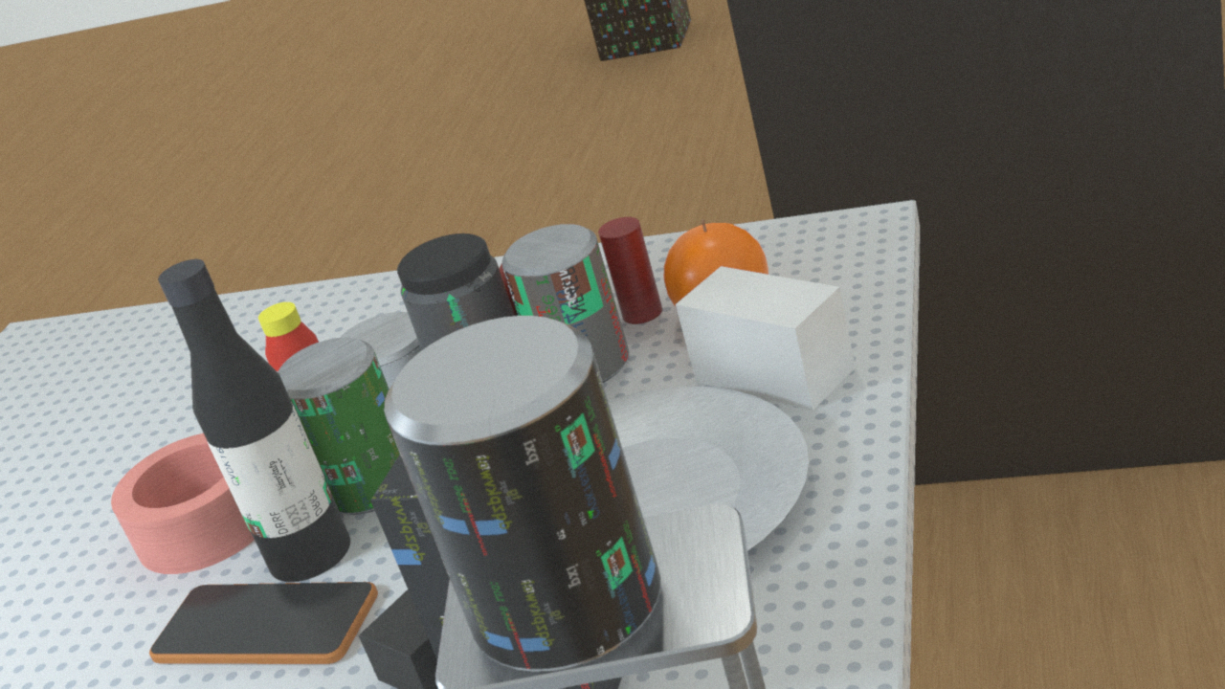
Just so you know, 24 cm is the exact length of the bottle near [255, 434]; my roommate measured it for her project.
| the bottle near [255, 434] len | 24 cm |
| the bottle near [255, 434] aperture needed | 6 cm |
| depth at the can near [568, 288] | 109.3 cm |
